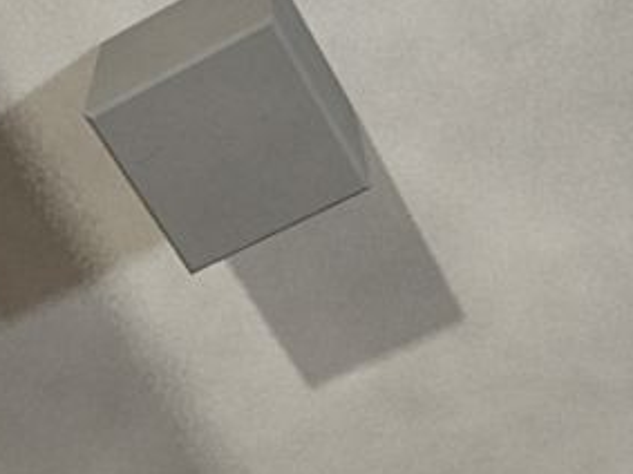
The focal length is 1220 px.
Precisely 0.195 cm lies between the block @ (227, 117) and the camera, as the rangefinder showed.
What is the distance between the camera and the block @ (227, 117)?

That 0.195 cm doesn't fit this picture. I'd estimate 0.195 m.

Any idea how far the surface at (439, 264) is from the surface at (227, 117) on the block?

0.074 m

